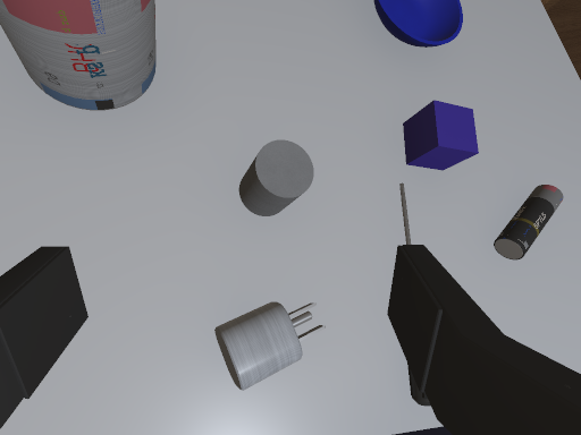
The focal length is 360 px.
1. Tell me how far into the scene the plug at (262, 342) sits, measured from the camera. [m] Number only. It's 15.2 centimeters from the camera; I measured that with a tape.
0.152
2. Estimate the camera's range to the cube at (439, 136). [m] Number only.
0.211
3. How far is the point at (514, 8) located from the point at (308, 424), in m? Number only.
0.372
